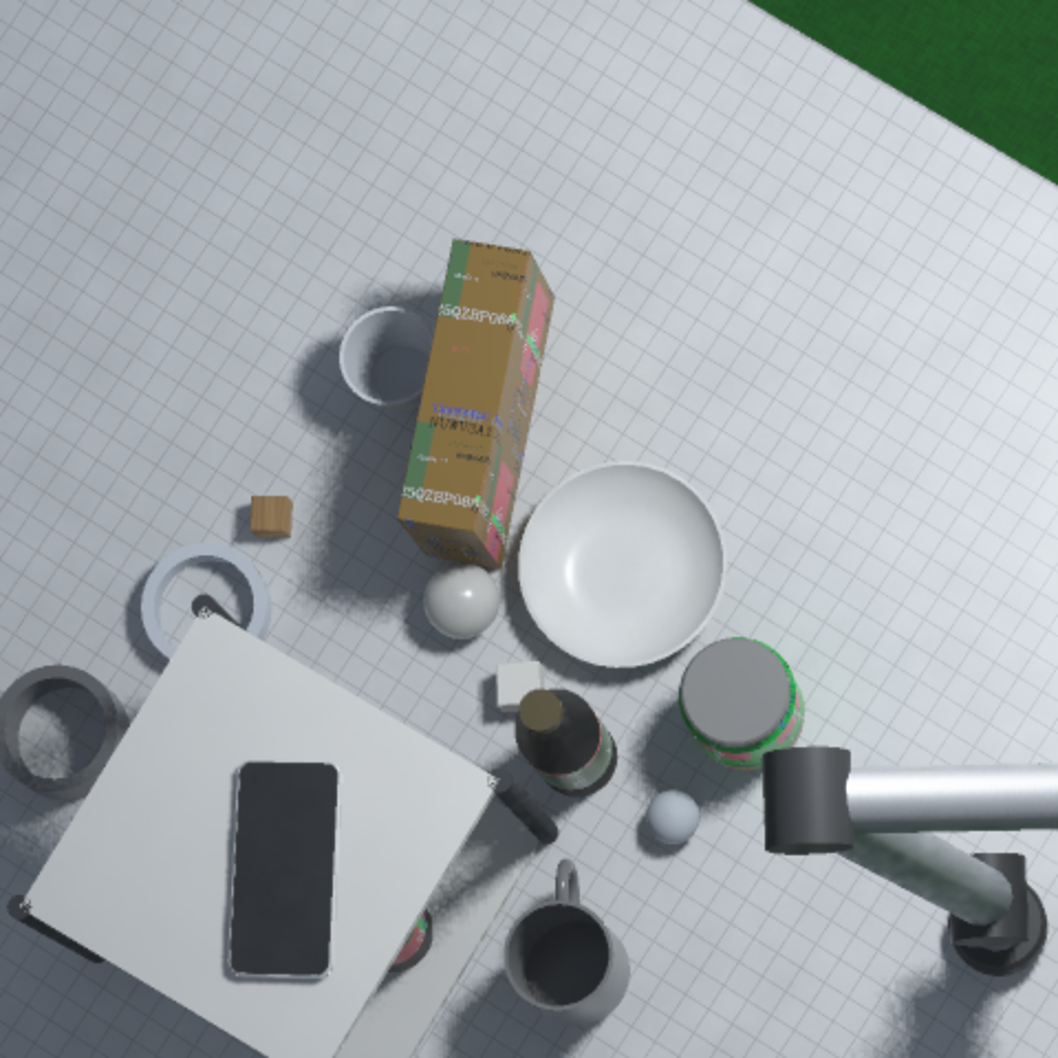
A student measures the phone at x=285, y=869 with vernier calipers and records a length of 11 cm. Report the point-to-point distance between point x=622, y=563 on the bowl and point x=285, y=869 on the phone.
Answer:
Roughly 32 cm
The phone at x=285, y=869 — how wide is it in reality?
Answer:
Roughly 5 cm
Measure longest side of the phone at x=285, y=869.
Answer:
11 cm
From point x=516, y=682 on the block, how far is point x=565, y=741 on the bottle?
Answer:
Roughly 12 cm
